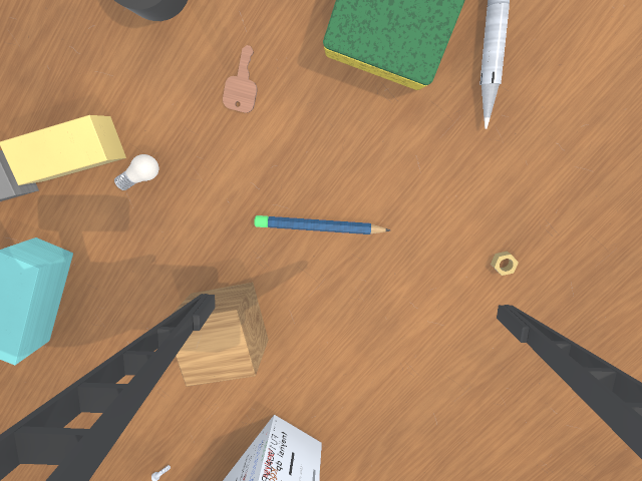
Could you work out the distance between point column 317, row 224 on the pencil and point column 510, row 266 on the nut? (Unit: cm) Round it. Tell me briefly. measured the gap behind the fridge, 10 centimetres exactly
16 centimetres or so.
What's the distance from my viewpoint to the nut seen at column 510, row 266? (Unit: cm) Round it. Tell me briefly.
The nut seen at column 510, row 266 sits about 31 centimetres away.
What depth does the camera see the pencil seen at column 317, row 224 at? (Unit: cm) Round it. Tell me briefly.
The camera is 31 centimetres from the pencil seen at column 317, row 224.
